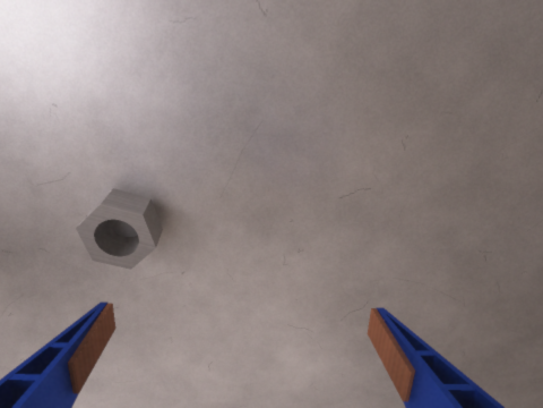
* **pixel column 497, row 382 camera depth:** 25.1 cm.
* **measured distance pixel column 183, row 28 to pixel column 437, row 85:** 10.9 cm.
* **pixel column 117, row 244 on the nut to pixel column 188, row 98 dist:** 8 cm.
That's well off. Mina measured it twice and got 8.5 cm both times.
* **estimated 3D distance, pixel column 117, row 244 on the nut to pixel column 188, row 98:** 8.5 cm.
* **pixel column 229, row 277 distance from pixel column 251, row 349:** 6.6 cm.
